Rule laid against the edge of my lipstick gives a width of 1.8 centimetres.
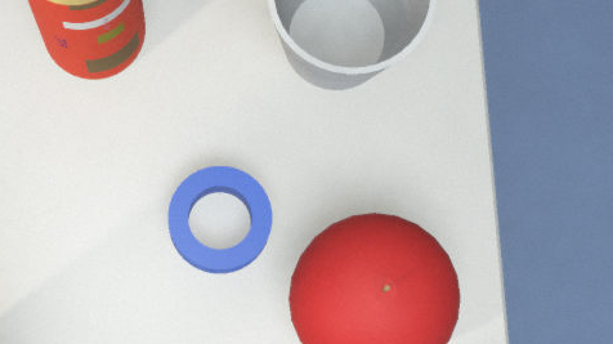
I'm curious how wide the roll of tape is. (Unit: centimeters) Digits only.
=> 5.1
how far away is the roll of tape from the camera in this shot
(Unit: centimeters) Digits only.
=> 70.7
